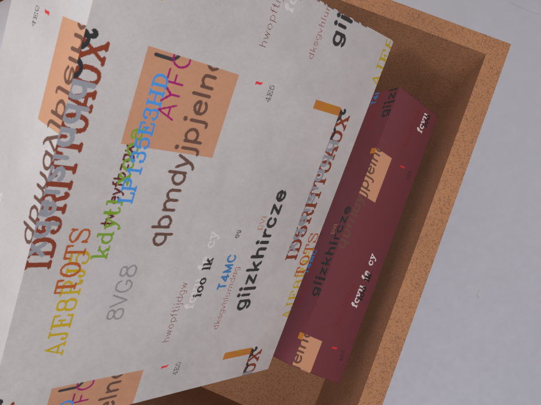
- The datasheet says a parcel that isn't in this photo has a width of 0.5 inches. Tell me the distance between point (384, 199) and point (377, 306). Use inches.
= 2.8
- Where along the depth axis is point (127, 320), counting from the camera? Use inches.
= 9.2
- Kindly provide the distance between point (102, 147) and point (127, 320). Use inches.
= 3.2
